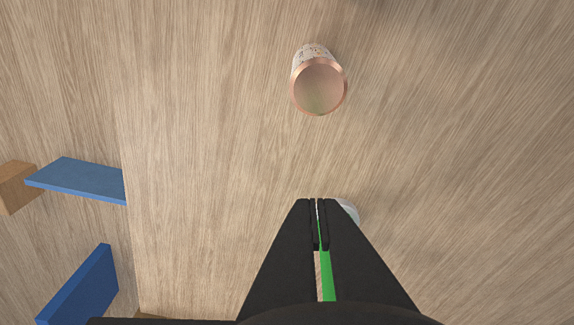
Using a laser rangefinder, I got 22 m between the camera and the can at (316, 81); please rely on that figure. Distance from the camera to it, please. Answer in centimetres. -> 22 m can't be right. It looks like about 22 centimetres.
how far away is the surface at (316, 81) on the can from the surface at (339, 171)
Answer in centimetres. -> 23 centimetres.
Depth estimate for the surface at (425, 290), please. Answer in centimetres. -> 58 centimetres.
